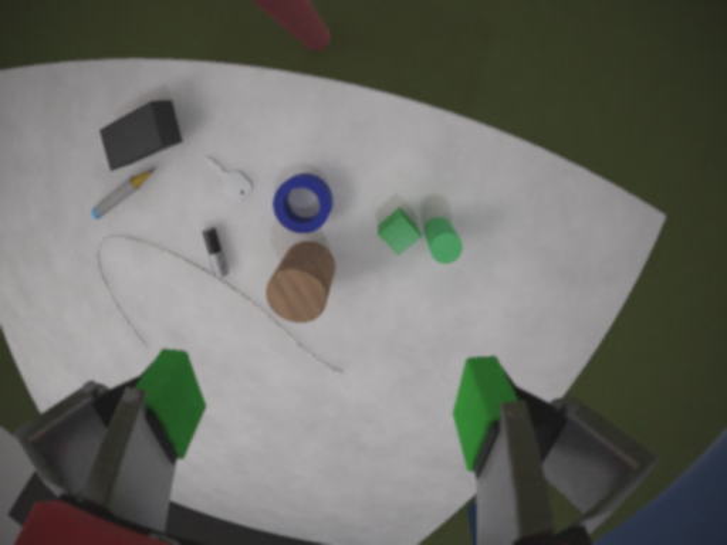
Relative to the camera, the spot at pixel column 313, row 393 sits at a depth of 16.1 in.
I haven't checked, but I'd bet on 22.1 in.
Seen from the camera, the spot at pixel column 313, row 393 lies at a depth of 16.1 in.
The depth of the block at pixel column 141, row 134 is 9.5 in.
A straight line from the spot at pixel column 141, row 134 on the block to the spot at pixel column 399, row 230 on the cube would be 9.7 in long.
